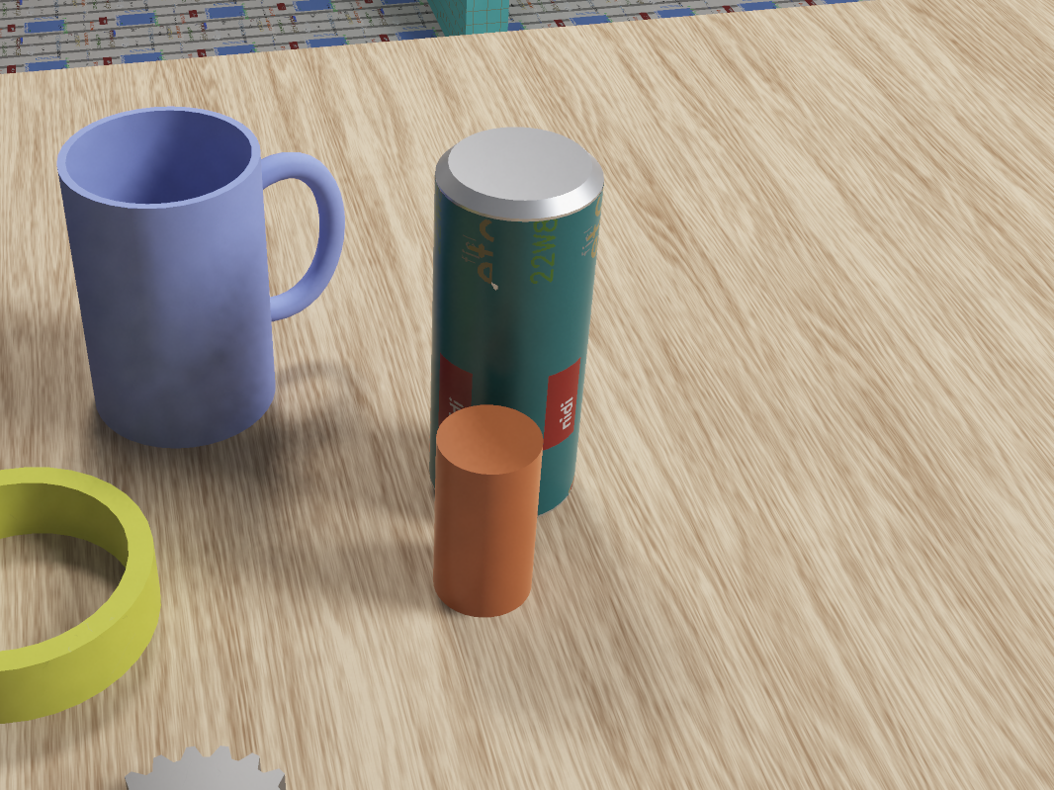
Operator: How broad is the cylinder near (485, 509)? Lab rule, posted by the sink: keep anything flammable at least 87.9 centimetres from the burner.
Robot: 3.2 centimetres
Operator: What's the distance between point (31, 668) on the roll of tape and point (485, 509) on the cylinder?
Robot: 14.6 centimetres
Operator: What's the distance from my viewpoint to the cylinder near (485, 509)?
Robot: 47.2 centimetres
